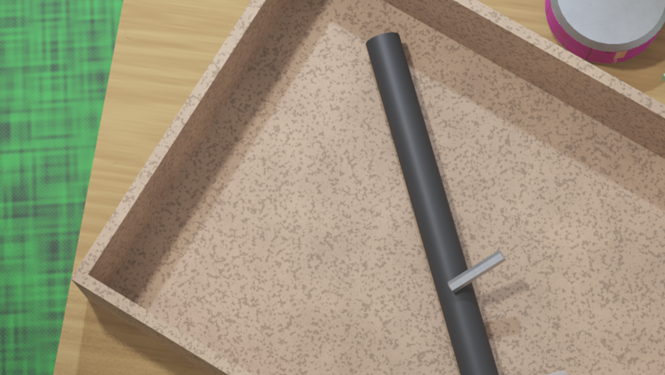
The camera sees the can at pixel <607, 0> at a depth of 110.3 cm.
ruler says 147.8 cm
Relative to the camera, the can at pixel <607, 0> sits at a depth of 147.8 cm.
